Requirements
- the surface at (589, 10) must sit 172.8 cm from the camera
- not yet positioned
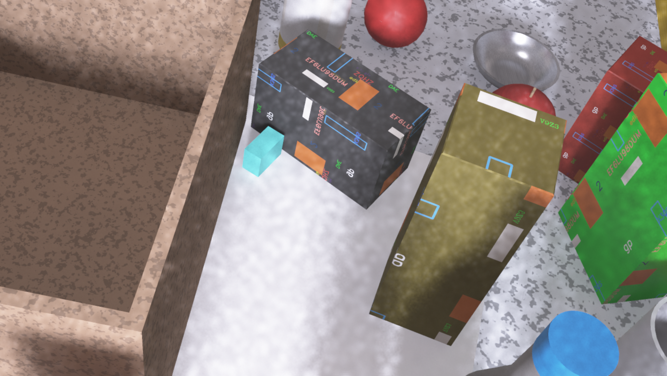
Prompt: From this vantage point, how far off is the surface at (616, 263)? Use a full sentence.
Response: Along the camera's viewing axis, the surface at (616, 263) is 57.4 cm out.

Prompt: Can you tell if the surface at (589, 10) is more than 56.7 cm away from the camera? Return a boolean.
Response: True

